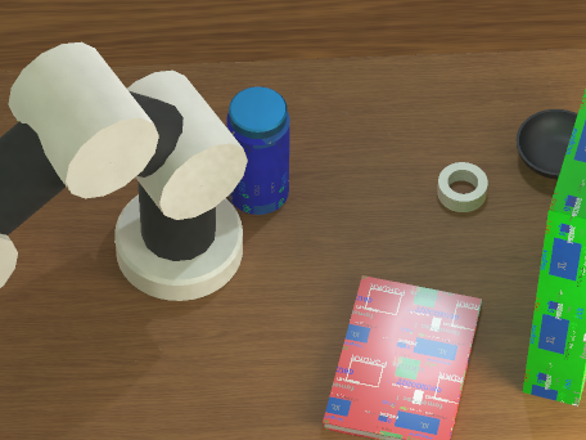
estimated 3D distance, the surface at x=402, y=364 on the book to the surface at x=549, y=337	0.17 metres
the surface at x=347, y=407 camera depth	2.6 metres
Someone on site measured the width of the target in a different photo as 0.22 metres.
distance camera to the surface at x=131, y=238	2.7 metres
